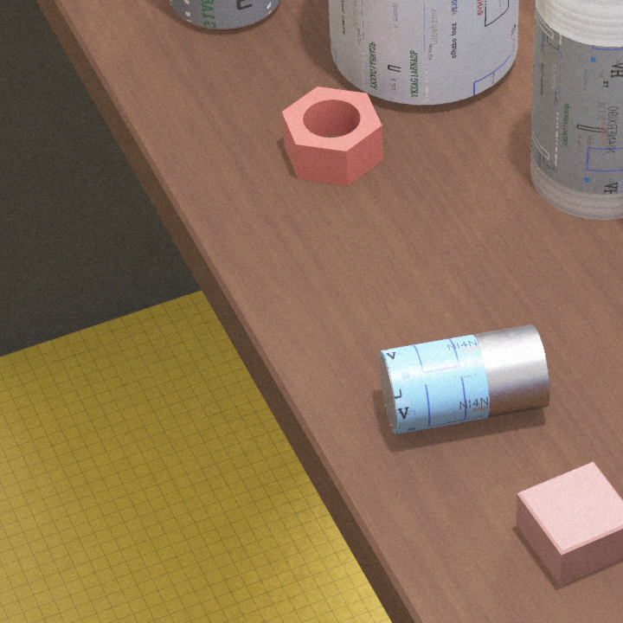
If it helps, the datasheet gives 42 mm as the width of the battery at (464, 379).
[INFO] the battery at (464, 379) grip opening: 42 mm
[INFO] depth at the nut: 1407 mm
